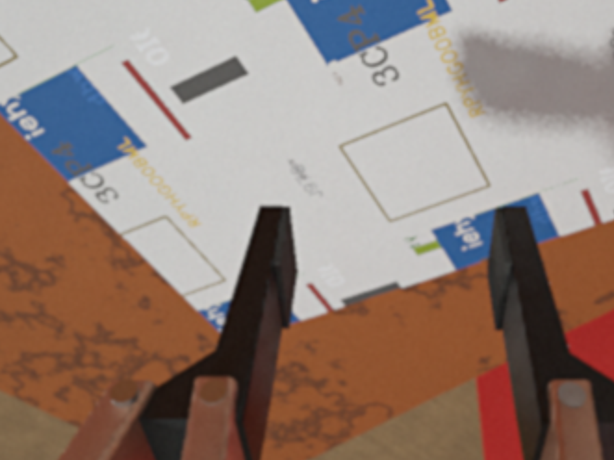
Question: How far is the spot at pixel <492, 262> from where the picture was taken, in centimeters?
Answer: 15.5 cm

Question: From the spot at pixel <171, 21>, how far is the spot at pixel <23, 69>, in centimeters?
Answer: 6.7 cm

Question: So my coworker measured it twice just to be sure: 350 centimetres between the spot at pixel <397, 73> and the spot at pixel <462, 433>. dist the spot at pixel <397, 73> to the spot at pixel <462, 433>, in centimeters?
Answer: 350 cm

